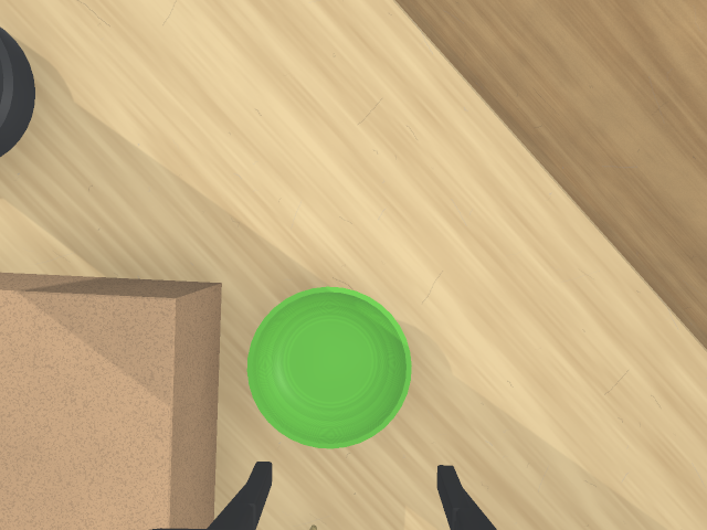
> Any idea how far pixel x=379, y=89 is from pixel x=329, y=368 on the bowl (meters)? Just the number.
0.169
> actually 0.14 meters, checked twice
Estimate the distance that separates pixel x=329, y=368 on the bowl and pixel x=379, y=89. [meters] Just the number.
0.14
